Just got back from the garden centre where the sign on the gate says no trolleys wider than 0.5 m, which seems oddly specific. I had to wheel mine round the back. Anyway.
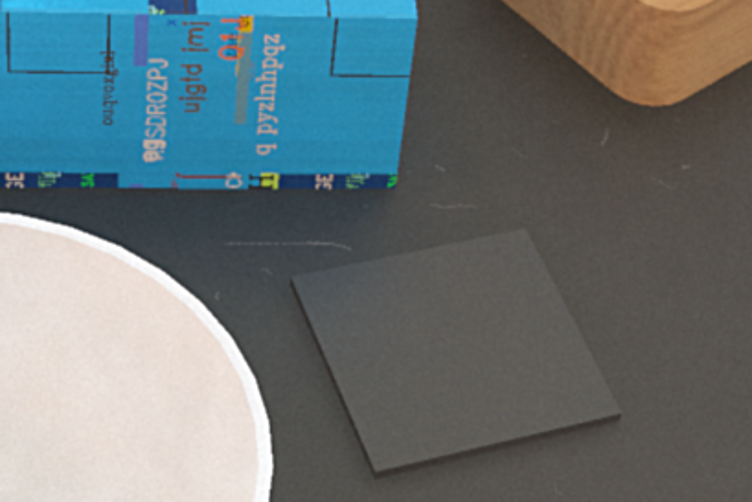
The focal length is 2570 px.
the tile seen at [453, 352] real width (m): 0.07
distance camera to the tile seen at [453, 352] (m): 0.73
